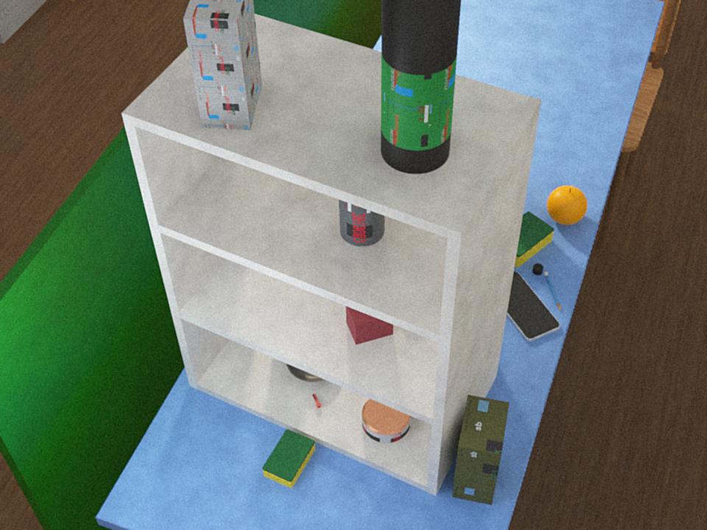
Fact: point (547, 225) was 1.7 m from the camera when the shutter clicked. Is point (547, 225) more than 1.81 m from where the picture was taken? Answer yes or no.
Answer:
No
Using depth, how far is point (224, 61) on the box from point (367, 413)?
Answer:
About 0.62 m
